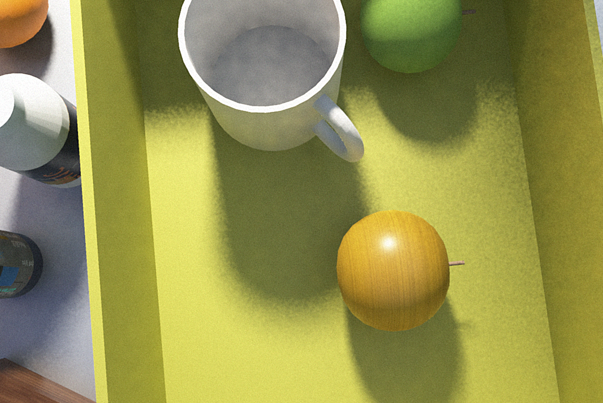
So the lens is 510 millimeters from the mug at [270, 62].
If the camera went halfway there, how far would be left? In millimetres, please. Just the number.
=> 255
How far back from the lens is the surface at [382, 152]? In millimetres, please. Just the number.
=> 504
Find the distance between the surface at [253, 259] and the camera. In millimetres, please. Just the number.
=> 496
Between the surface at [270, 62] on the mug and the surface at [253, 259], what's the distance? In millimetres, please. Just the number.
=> 151
